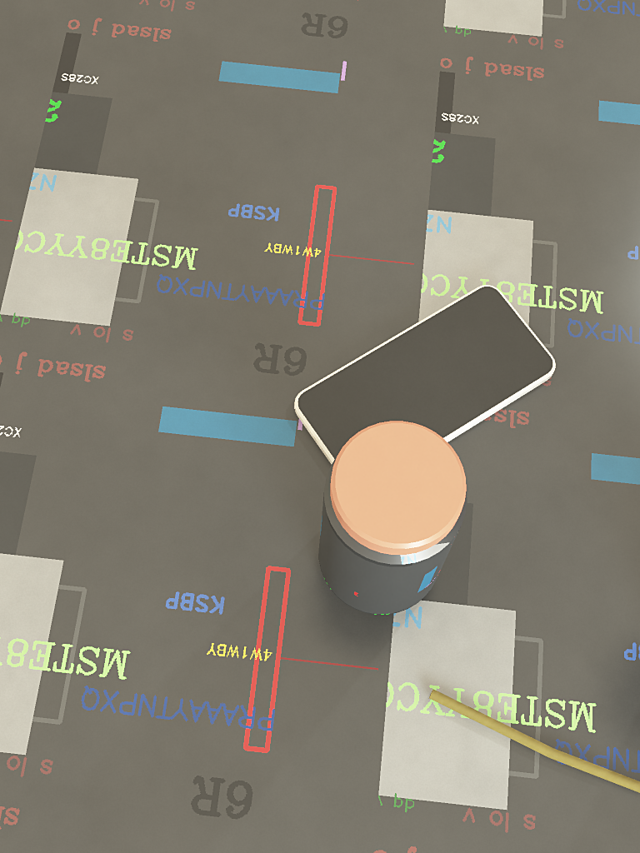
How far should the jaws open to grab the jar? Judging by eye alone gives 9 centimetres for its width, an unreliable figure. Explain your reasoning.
Distance from the camera ≈ 59.8 cm
Endpoints: (323, 511), (461, 524)
Apparent size = √((461 − 323)² + (524 − 511)²) = 139 px
Focal length ≈ 1180 px
Actual size = distance from the camera × apparent size / focal length = 59.8 × 139 / 1180 = 7.0 cm
